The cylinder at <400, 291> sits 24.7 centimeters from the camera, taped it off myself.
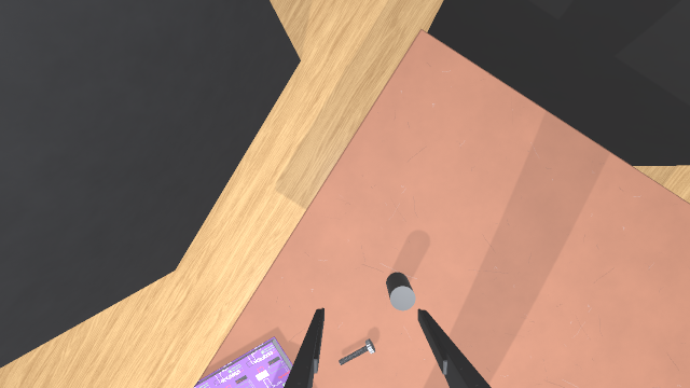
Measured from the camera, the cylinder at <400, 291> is 24.7 centimeters away.
